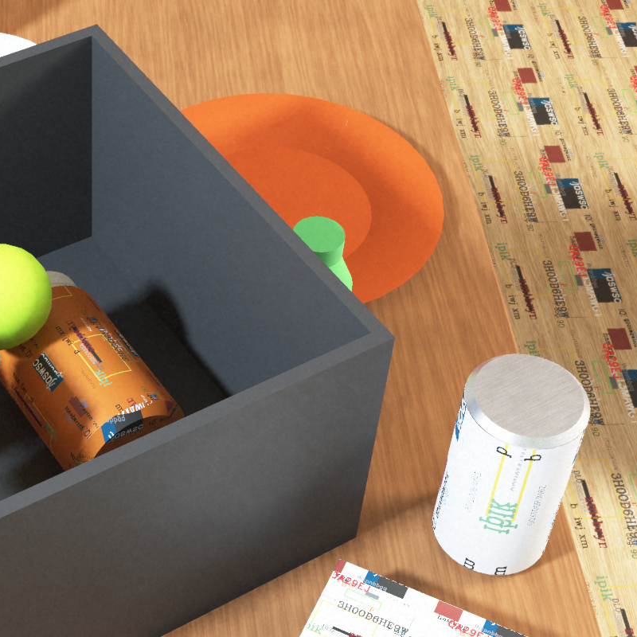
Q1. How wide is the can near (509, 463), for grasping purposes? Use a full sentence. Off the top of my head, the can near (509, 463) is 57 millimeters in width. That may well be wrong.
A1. The width across the can near (509, 463) works out to 64 millimeters.

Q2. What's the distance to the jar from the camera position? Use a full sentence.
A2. The camera is separated from the jar by 927 millimeters.

